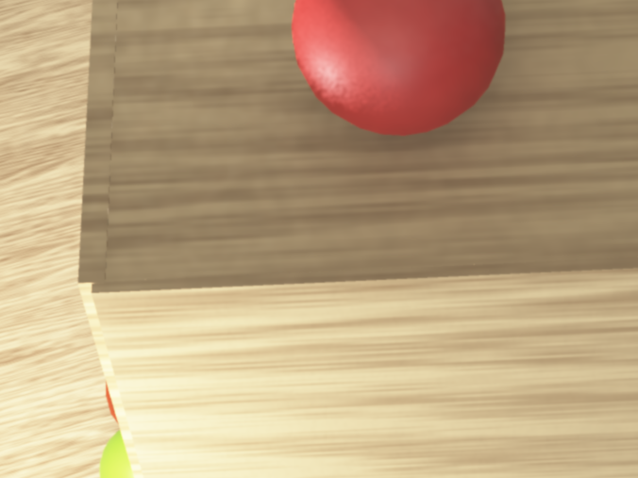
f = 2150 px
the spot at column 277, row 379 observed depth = 707mm.
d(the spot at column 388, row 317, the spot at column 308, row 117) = 70mm.
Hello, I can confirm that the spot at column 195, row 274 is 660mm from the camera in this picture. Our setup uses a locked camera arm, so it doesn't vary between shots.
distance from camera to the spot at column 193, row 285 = 658mm.
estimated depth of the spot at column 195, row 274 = 660mm.
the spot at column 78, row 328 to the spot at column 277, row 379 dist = 807mm.
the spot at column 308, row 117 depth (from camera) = 690mm.
